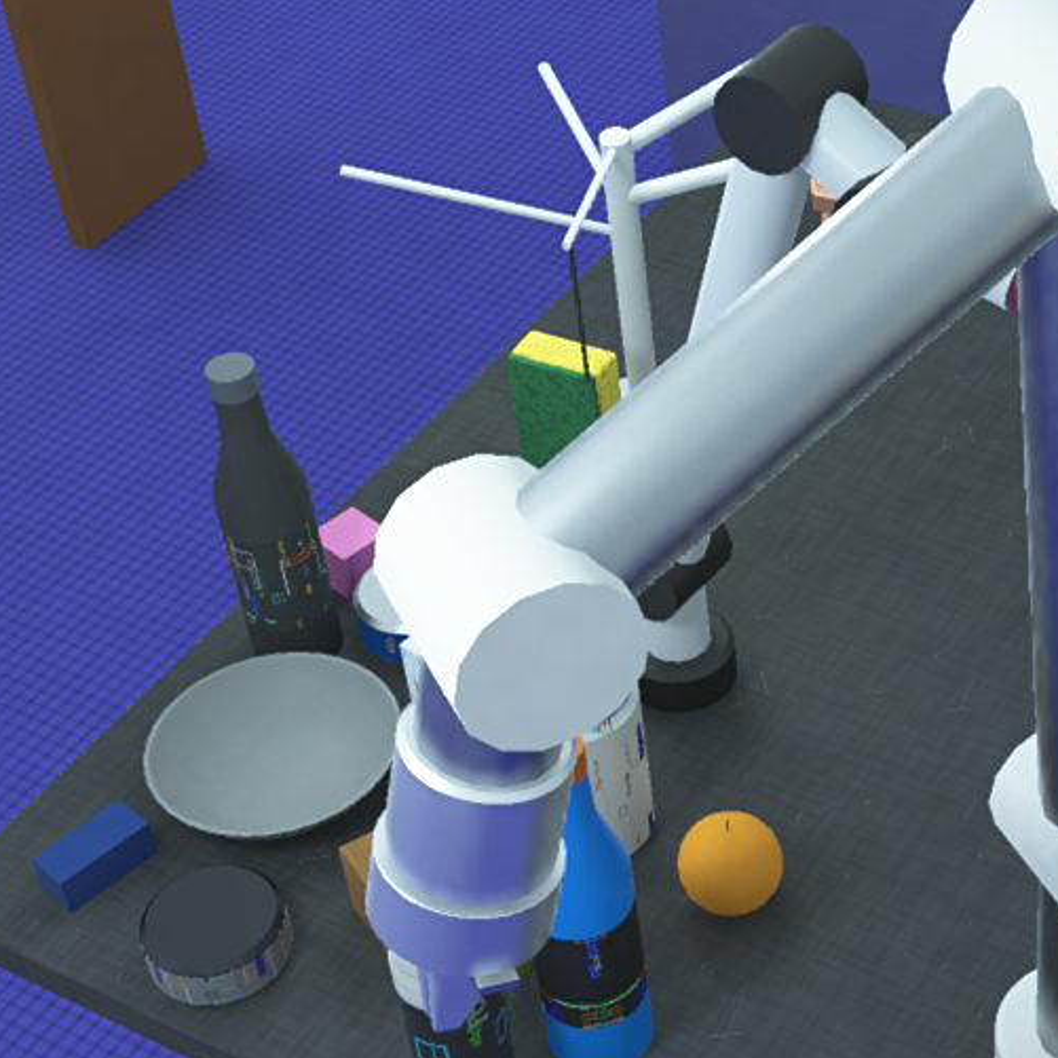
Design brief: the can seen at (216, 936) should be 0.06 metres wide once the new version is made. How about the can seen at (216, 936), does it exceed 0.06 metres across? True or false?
true
